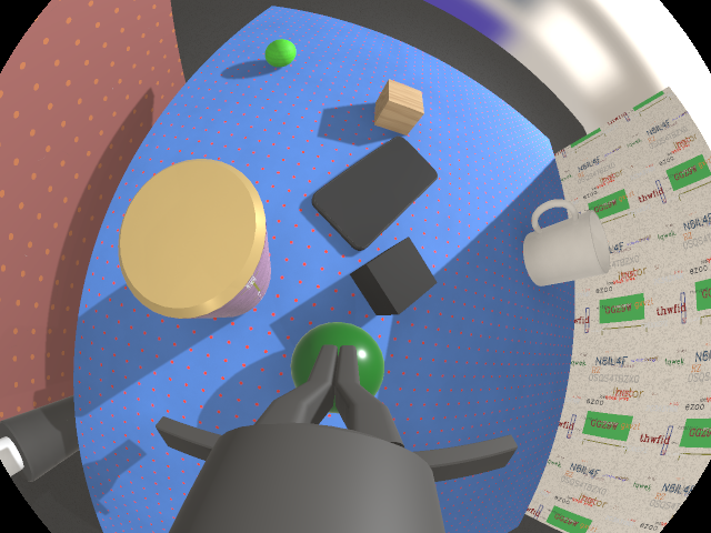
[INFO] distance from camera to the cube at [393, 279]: 7.3 inches
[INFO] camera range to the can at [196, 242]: 3.4 inches
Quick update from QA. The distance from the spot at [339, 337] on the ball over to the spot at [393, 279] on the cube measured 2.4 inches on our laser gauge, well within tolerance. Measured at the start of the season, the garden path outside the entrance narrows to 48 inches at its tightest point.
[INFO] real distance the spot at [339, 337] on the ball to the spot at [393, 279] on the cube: 2.4 inches
